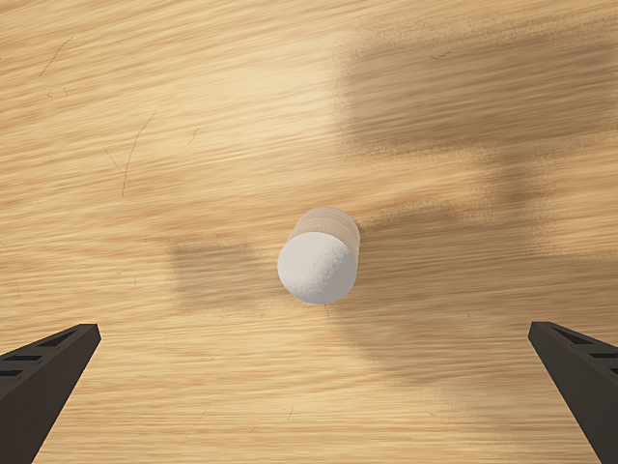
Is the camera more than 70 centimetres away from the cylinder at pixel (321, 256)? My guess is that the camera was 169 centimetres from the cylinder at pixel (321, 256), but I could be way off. Nope.
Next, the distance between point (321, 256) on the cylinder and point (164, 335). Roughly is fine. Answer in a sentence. The 3D distance between point (321, 256) on the cylinder and point (164, 335) comes to 11 centimetres.
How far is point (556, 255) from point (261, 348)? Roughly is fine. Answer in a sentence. Taking depth into account, point (556, 255) and point (261, 348) are 14 centimetres apart.
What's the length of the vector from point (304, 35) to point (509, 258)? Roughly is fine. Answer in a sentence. The distance from point (304, 35) to point (509, 258) is 12 centimetres.
